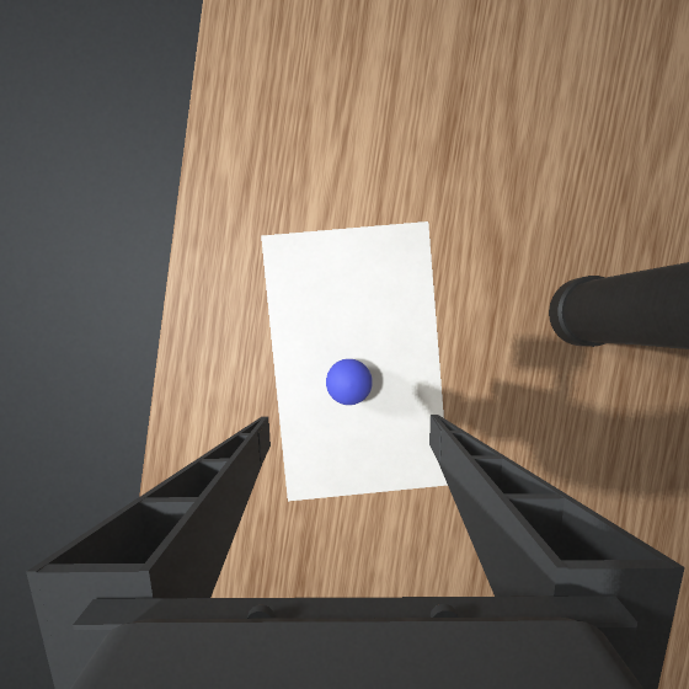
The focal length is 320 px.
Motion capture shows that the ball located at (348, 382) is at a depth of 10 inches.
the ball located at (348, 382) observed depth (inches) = 10
